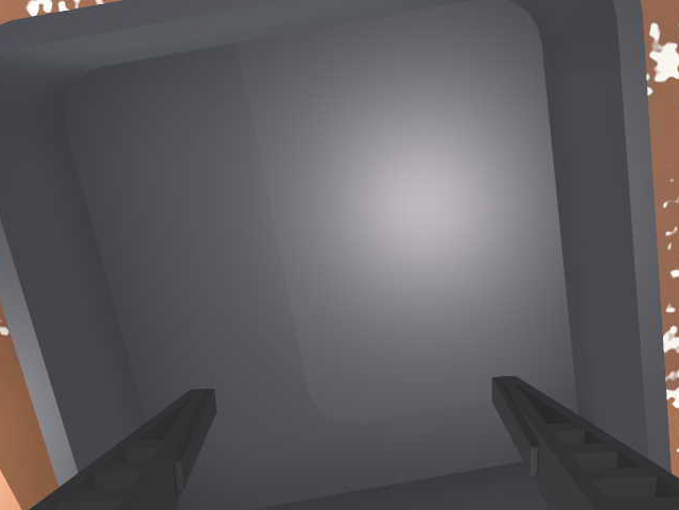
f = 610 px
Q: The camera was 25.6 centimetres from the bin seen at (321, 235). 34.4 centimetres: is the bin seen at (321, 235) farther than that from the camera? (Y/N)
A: N
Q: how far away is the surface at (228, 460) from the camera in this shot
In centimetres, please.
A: 27.8 centimetres
